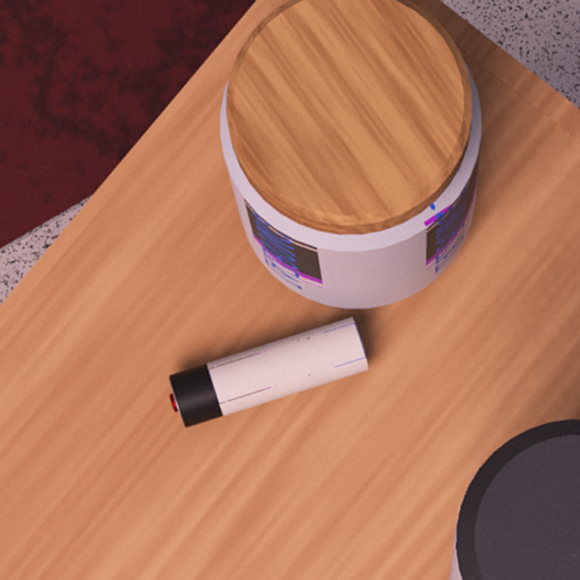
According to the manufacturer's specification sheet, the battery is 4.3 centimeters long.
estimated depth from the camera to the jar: 58.9 centimeters
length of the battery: 4.3 centimeters
